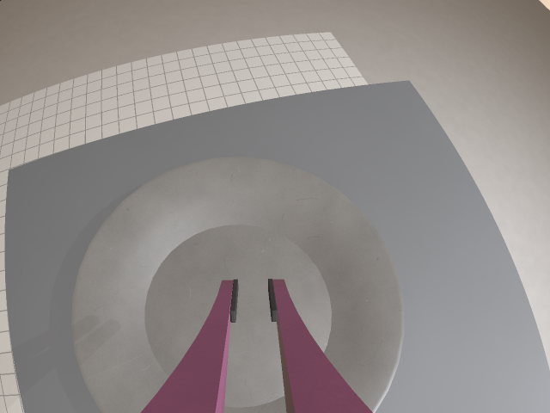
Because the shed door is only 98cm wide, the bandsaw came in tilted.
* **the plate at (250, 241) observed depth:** 23cm.
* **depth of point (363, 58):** 138cm.
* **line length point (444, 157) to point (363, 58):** 129cm.
